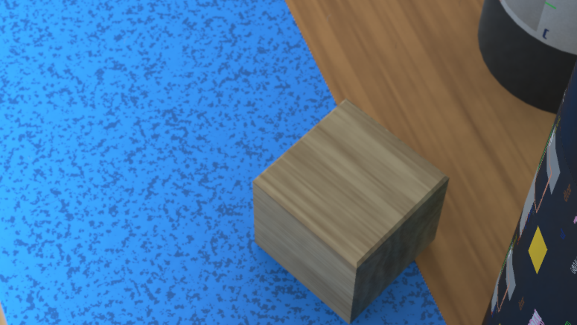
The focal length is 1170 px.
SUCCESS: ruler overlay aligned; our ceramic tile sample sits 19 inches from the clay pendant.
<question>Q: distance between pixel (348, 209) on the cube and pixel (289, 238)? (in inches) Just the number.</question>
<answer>1.1</answer>
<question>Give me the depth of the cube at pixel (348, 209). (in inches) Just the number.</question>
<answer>15.3</answer>
